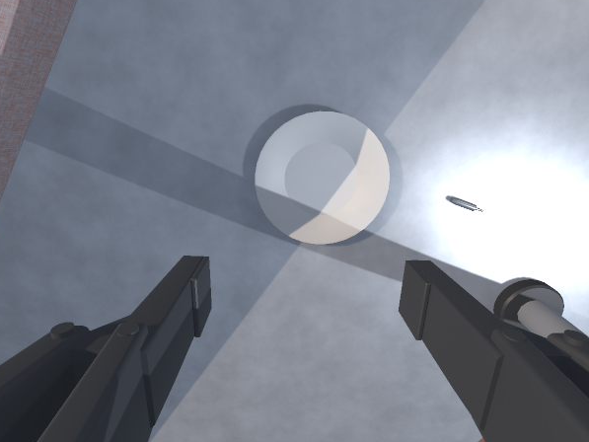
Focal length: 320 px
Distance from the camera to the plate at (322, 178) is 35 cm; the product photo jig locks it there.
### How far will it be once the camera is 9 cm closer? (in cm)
26 cm

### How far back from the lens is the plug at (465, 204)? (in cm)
35.2 cm

